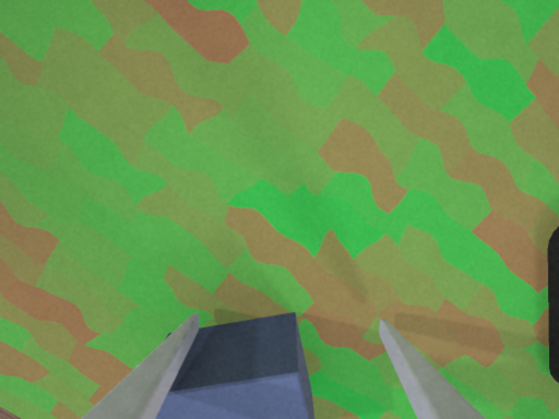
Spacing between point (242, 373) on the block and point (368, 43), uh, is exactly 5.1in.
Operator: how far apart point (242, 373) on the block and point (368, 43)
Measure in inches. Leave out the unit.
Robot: 5.1
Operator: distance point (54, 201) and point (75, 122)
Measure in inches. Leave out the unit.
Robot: 1.4
